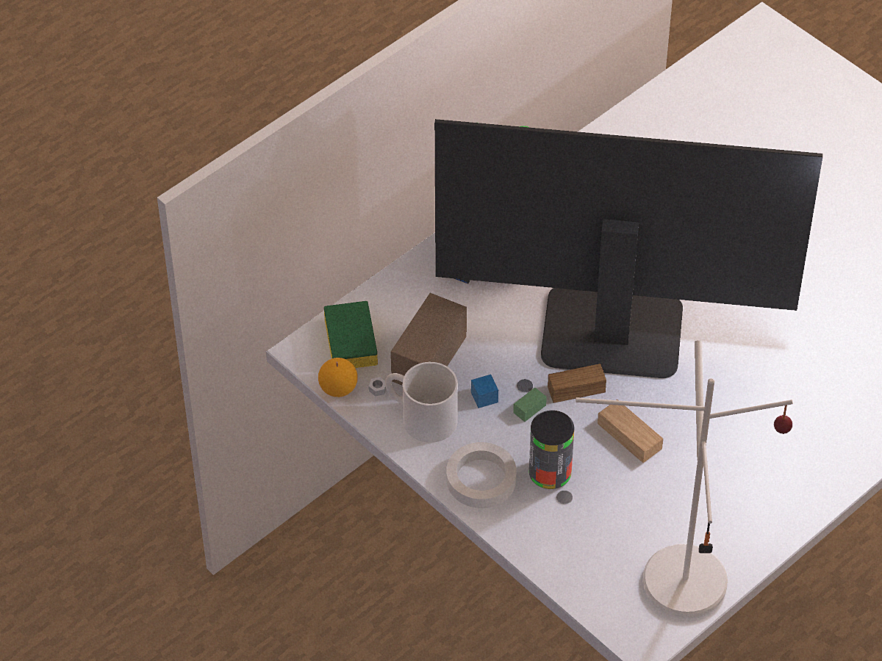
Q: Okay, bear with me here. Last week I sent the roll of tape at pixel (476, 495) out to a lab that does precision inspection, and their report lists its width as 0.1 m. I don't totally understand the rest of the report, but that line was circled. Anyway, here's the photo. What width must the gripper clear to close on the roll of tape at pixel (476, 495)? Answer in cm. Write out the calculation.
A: Real size ≈ 10.0 cm, as given
Answer: 10.0 cm
